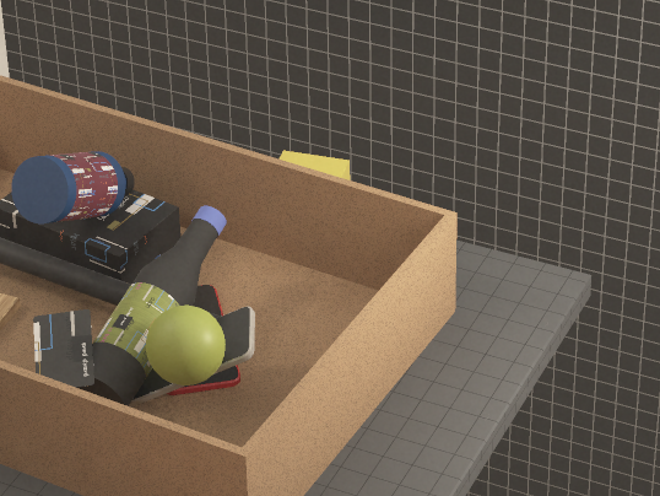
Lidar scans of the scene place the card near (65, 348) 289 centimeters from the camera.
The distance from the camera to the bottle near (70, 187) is 298 centimeters.
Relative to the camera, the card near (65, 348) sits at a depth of 289 centimeters.
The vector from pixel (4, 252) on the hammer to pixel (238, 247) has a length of 31 centimeters.
